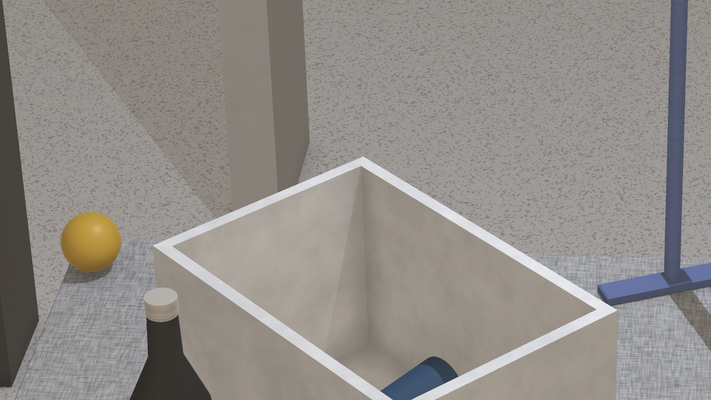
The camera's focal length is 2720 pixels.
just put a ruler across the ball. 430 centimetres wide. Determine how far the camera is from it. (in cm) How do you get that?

430 centimetres can't be right, so I'll go by the picture.
Real span: about 6.6 cm
Opposite edges: (69, 262), (112, 220)
Span in the image = sqrt((112 - 69)^2 + (262 - 220)^2) = 60 px
Distance = focal length * real span / span in the image = 2720 * 6.6 / 60 = 299.2 cm
